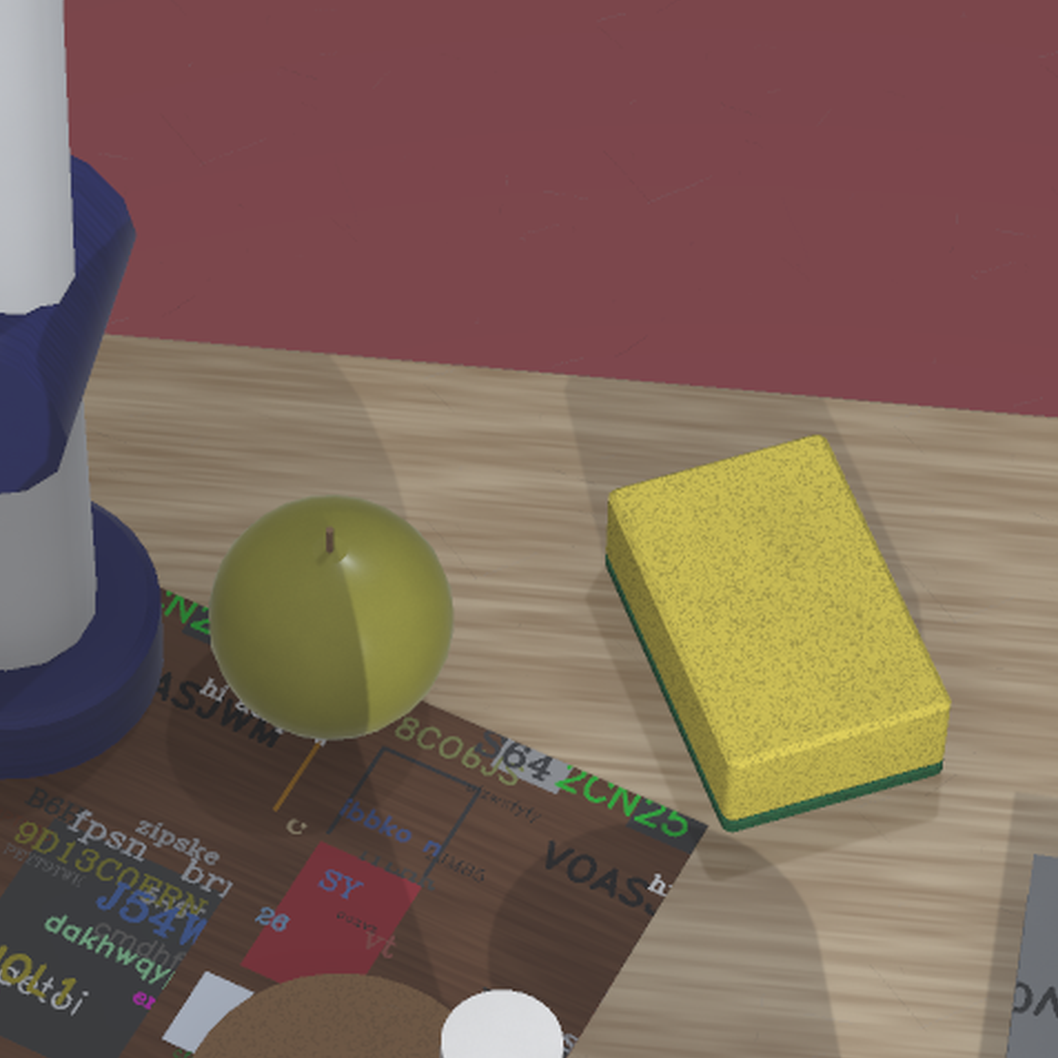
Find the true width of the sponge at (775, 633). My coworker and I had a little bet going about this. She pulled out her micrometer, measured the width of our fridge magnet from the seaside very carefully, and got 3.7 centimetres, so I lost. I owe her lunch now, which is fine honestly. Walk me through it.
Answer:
Depth ≈ 190.0 cm
Edges: (660, 683), (893, 579)
Size in the image = √((893 - 660)² + (683 - 579)²) = 255 px
Focal length ≈ 6060 px
Actual size = depth · size in the image / focal length = 190.0 · 255 / 6060 = 8.0 cm
